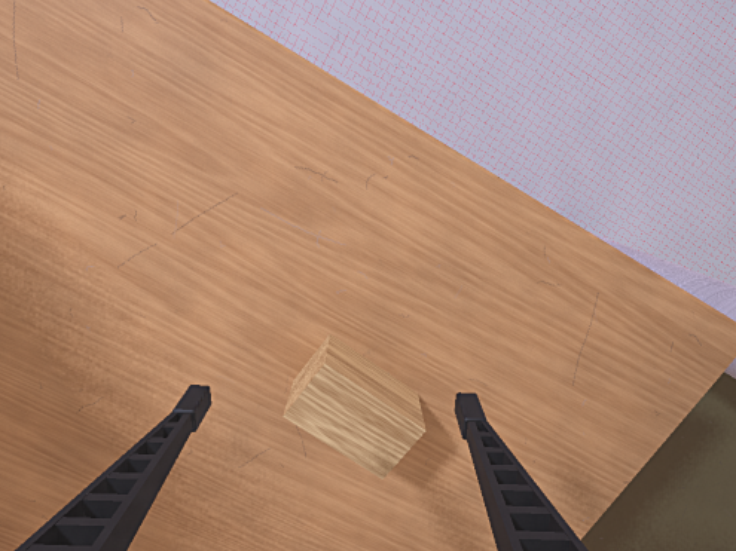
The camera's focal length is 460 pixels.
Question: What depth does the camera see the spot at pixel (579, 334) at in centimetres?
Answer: 28.7 cm

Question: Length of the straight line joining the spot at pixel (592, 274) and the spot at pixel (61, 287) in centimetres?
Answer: 31.5 cm

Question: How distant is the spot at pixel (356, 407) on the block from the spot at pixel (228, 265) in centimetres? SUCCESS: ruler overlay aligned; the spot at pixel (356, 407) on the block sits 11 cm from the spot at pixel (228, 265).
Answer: 11 cm

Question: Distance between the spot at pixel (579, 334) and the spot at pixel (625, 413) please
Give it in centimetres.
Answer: 6.6 cm

